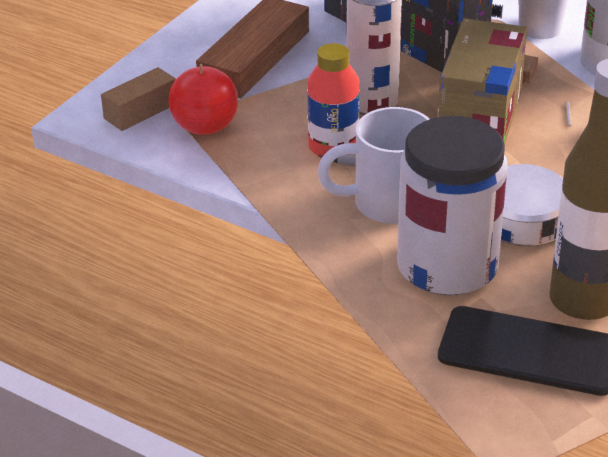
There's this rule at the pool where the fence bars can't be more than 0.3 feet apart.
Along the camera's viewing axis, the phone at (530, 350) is 3.9 feet out.
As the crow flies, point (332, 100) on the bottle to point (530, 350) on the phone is 1.1 feet.
